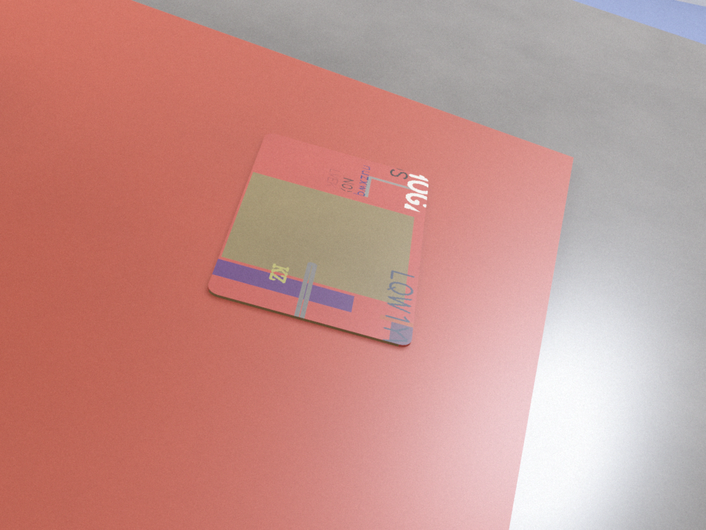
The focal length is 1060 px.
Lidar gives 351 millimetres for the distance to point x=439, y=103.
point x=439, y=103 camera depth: 351 millimetres
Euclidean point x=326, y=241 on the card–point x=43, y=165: 73 millimetres
